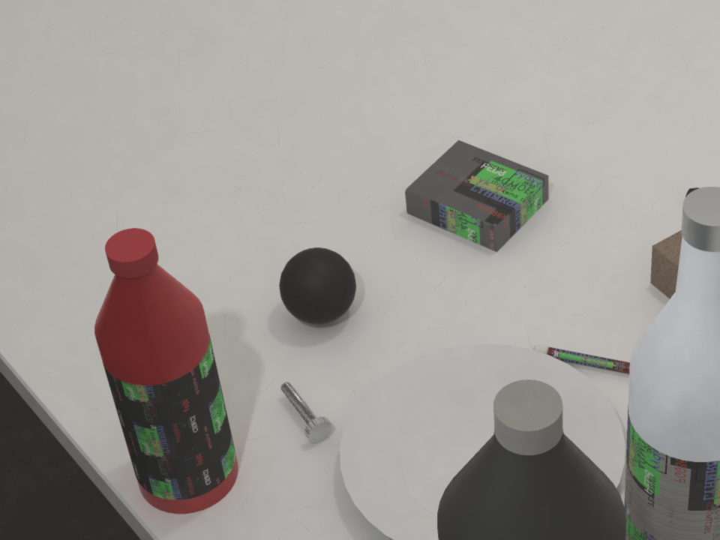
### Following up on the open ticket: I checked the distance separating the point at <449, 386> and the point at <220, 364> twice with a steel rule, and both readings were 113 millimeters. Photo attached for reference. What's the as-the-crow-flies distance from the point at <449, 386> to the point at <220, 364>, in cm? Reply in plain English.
11.3 centimetres, as you mentioned.

